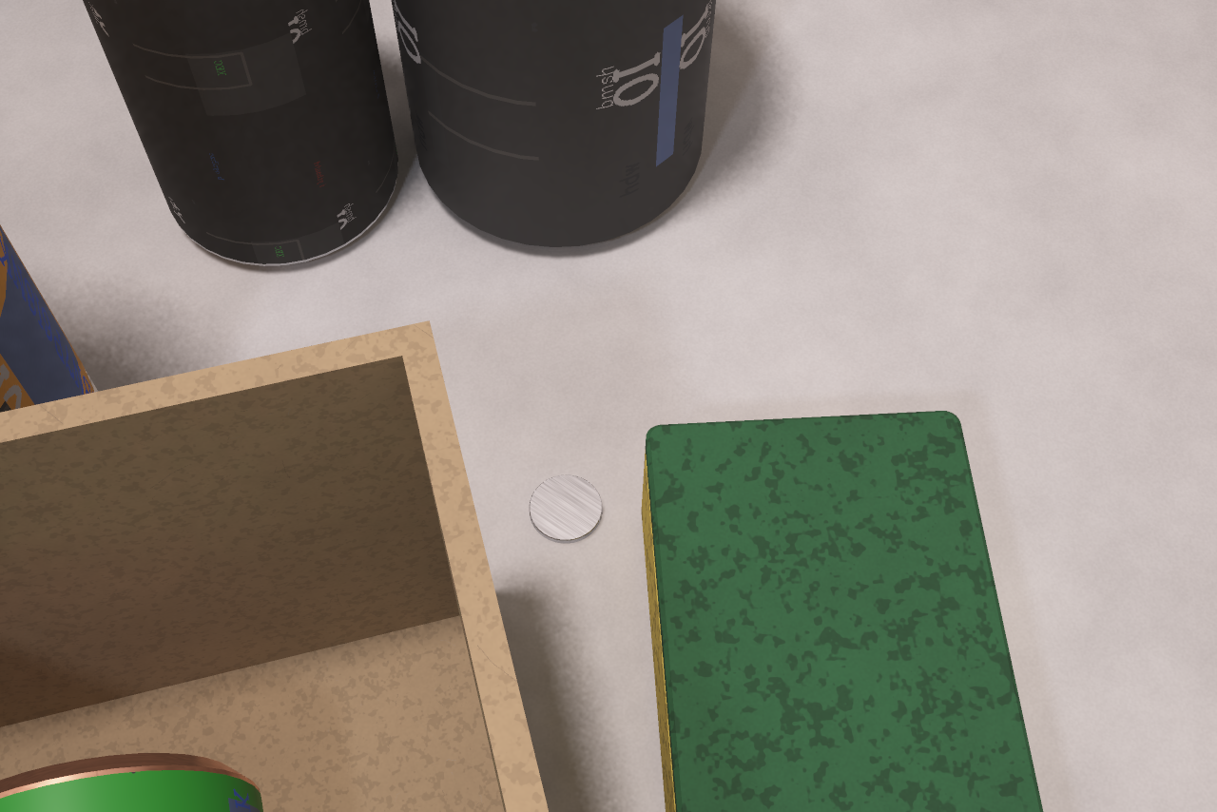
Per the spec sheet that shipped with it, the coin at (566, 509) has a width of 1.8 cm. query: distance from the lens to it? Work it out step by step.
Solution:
True size ~ 1.8 cm (given)
Opposite edges: (529, 503), (601, 514)
Size in the image = sqrt((601 - 529)**2 + (514 - 503)**2) = 73 px
Focal length ~ 1430 px
Depth = focal length * true size / size in the image = 1430 * 1.8 / 73 = 35.3 cm
